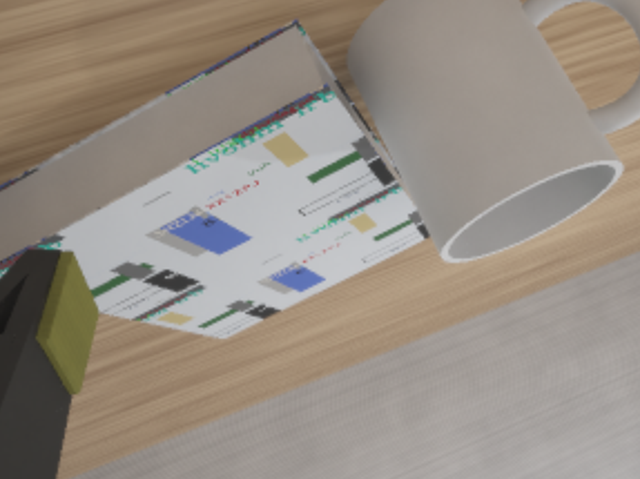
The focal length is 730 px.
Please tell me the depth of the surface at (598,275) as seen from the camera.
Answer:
103.8 centimeters
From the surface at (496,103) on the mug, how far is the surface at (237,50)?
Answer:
9.4 centimeters
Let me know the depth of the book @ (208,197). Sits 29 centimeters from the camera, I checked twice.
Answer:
29 centimeters
